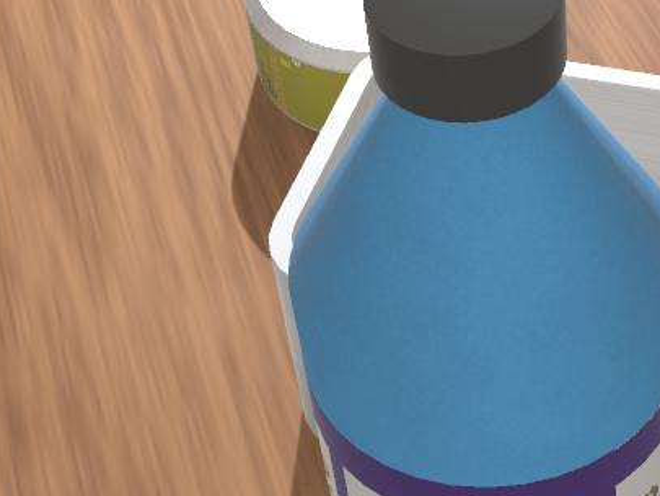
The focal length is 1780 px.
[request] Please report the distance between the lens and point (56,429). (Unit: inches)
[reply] Somewhere near 18.2 inches.
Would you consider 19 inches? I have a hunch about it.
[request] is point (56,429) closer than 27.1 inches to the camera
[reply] yes
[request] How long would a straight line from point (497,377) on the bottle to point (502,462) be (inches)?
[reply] Around 0.7 inches, point to point.
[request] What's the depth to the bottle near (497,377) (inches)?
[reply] Somewhere near 10.9 inches.
